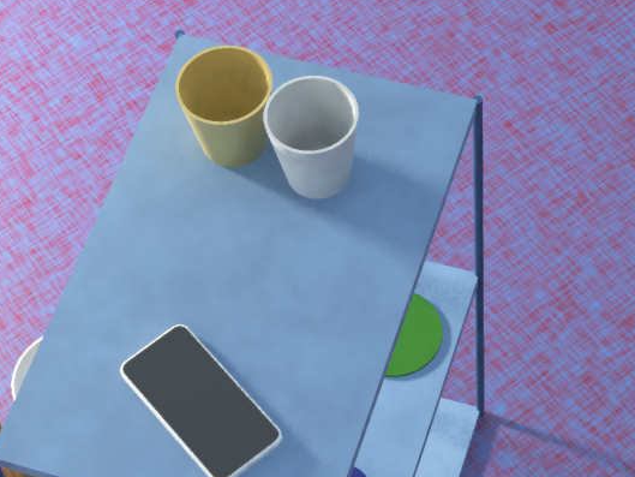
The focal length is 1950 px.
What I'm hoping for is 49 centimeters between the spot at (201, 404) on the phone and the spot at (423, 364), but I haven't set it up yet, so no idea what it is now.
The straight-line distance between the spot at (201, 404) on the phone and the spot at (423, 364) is 42 centimeters.
